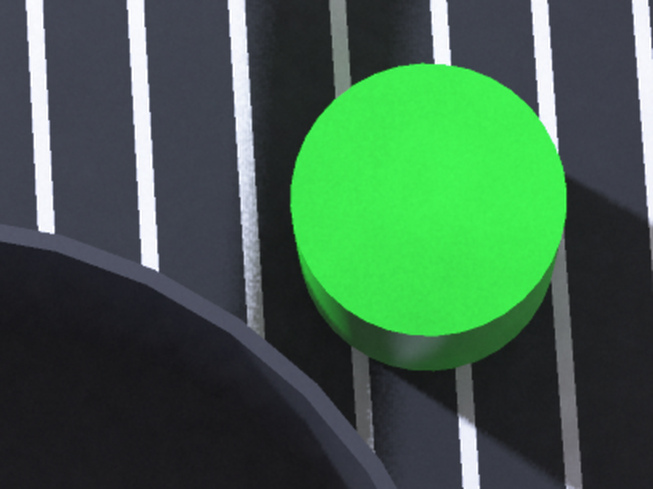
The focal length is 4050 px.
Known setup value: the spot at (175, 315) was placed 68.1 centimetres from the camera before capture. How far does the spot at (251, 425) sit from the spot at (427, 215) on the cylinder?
6.8 centimetres

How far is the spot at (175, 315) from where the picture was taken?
68.1 centimetres

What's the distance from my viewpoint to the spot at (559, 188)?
72 centimetres

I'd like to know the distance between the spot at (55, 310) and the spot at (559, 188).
9.4 centimetres

